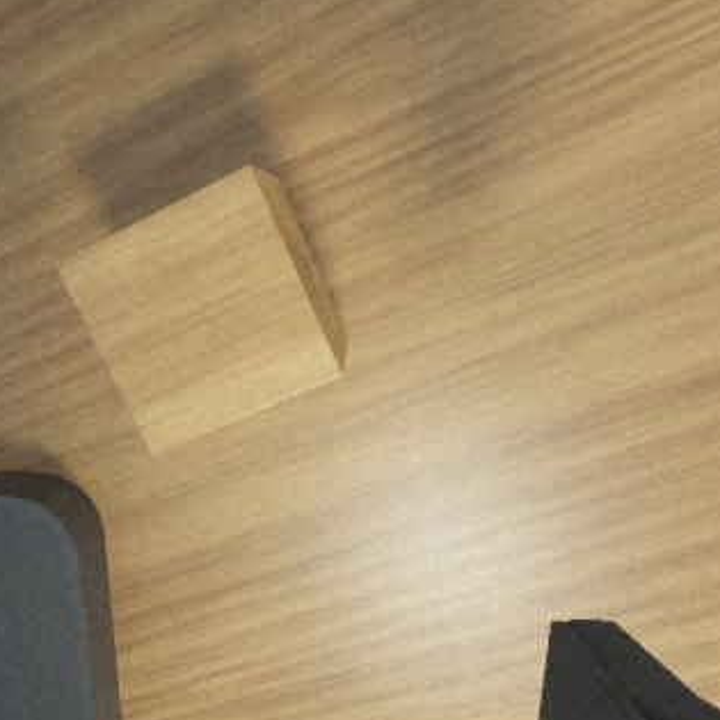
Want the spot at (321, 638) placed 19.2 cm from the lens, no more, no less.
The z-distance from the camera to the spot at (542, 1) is 22.2 cm.
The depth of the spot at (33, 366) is 24.1 cm.
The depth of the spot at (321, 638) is 25.9 cm.
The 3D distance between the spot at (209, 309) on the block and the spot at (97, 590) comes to 12.6 cm.
